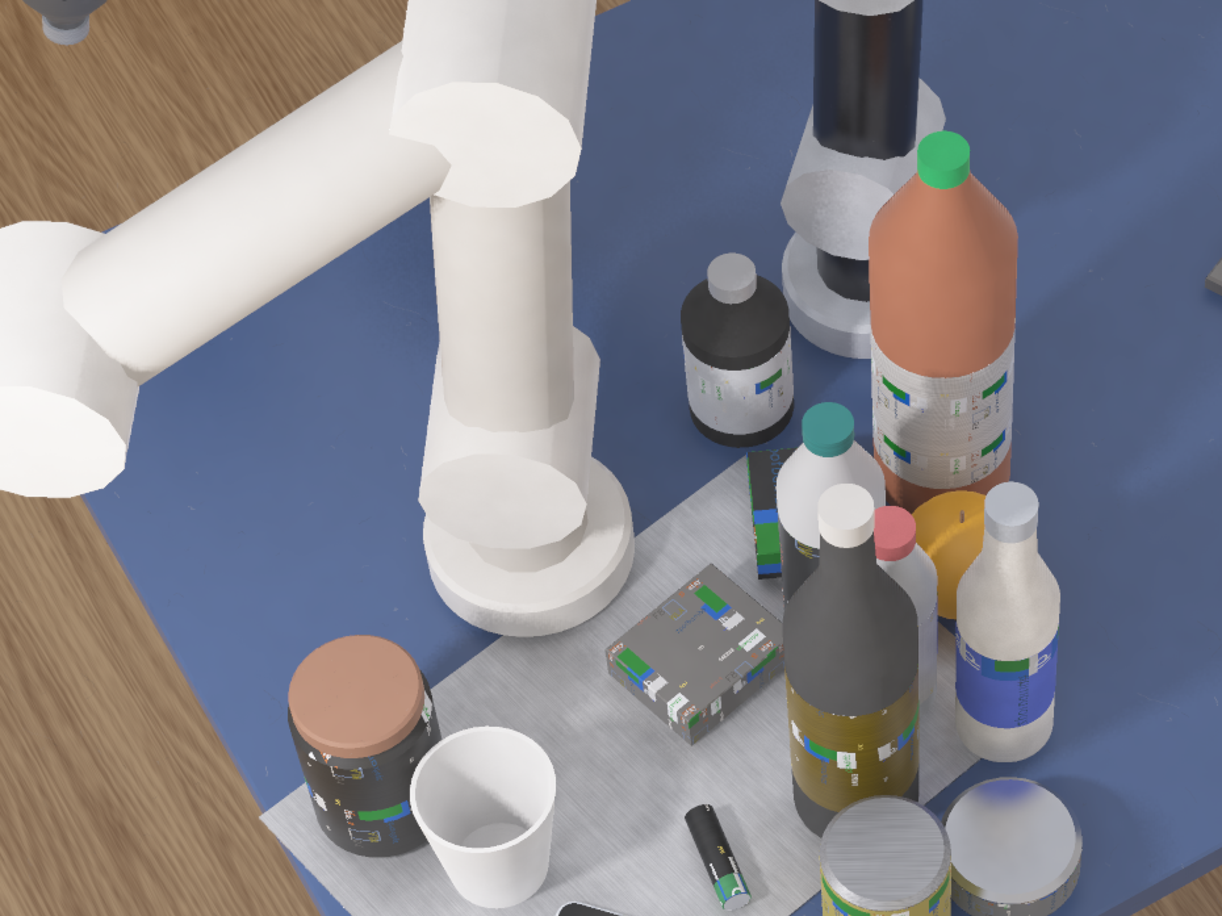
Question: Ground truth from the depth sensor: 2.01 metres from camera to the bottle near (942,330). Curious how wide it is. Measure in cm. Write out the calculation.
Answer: Depth ≈ 201.0 cm (from the question)
Endpoints: (870, 323), (1015, 323)
Apparent size = 1015 - 870 = 145 px
Focal length ≈ 3370 px
Actual size = depth · apparent size / focal length = 201.0 · 145 / 3370 = 8.6 cm
